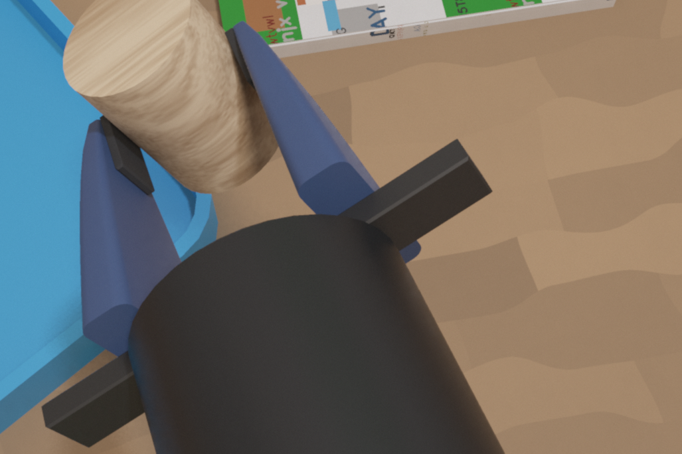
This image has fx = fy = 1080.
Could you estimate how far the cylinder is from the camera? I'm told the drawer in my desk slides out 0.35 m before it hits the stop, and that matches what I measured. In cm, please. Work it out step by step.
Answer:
Actual size ≈ 5.7 cm
Opposite edges: (92, 3), (267, 162)
Apparent size = √((267 − 92)² + (162 − 3)²) = 236 px
Depth = focal length × actual size ÷ apparent size = 1080 × 5.7 ÷ 236 = 26.1 cm
